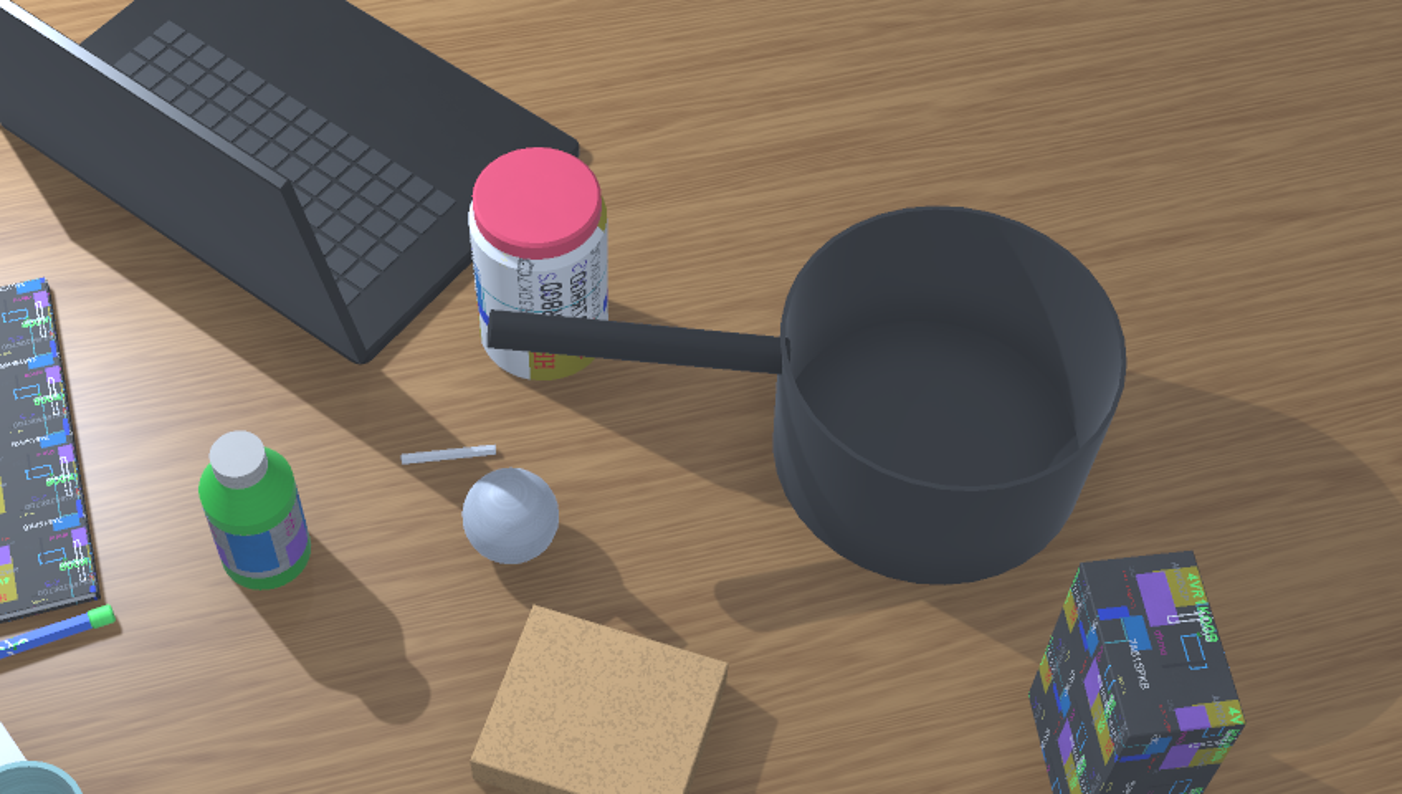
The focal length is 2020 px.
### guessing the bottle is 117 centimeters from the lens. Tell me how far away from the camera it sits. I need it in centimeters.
The bottle is at a depth of 112.1 centimeters.

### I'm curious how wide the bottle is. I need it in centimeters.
The physical width of the bottle comes out to 5.1 centimeters.

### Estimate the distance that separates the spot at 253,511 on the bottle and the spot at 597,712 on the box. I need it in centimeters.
A string stretched from the spot at 253,511 on the bottle to the spot at 597,712 on the box would measure 22.1 centimeters.

